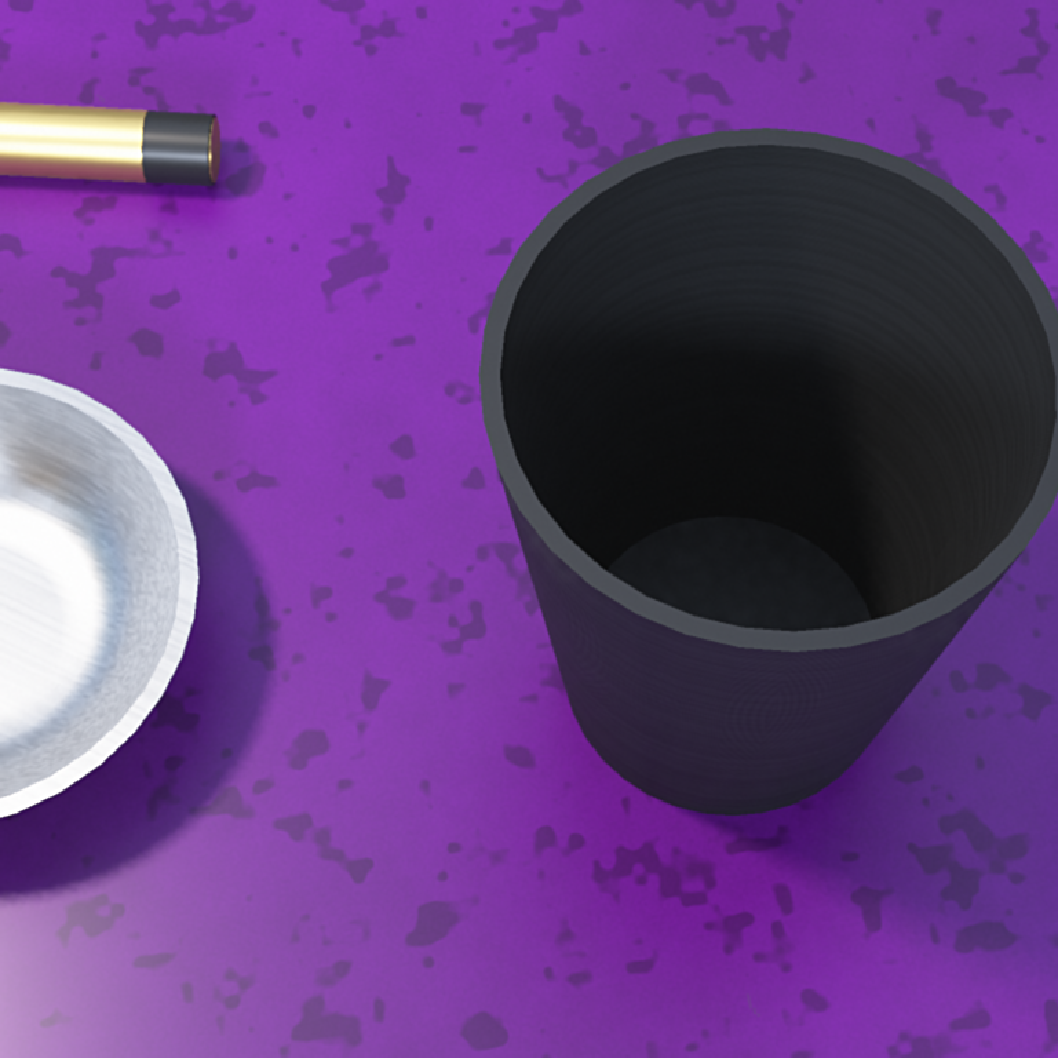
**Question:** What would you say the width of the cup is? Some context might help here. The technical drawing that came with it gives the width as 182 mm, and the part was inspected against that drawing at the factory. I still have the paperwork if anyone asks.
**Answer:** The cup measures 182 mm across.

